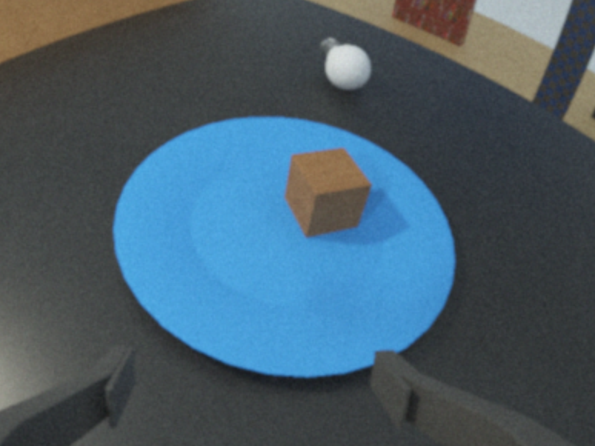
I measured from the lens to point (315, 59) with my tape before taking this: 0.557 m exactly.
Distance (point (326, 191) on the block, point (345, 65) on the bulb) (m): 0.232
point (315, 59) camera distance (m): 0.557
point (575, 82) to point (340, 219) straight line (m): 1.787
